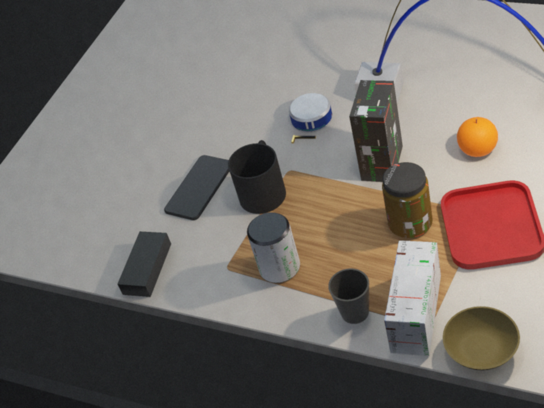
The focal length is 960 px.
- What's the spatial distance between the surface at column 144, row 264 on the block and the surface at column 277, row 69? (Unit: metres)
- 0.59 metres
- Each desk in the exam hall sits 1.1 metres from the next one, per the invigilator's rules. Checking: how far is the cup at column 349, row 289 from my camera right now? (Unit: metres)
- 1.61 metres
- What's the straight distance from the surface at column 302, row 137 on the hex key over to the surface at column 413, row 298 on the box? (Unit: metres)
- 0.53 metres
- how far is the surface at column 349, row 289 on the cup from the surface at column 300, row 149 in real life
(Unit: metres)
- 0.4 metres
